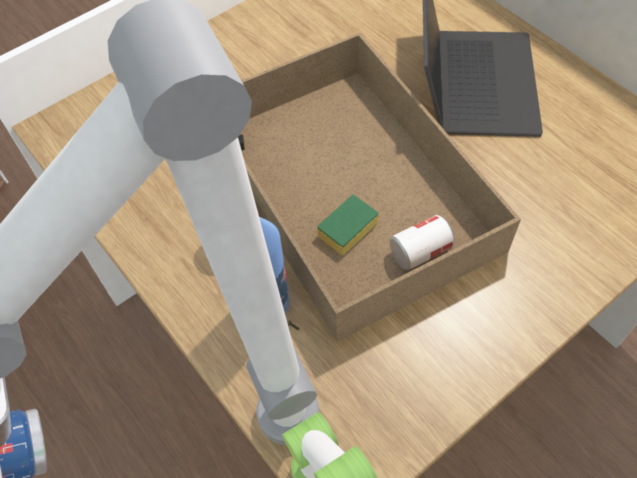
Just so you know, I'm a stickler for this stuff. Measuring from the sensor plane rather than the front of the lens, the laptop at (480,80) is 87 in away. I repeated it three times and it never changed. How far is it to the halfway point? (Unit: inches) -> That would be 43.5 in.
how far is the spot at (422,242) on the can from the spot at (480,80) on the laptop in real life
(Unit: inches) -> Straight line: 27.9 in.
